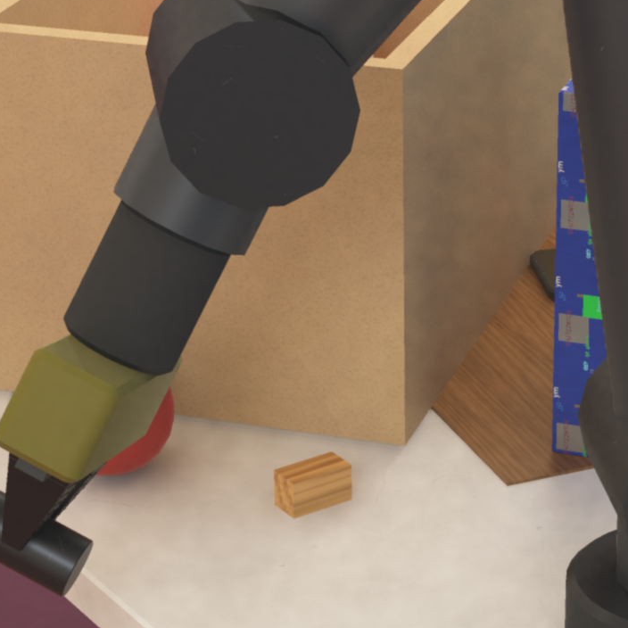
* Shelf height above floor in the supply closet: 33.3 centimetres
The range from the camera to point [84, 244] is 142.6 centimetres.
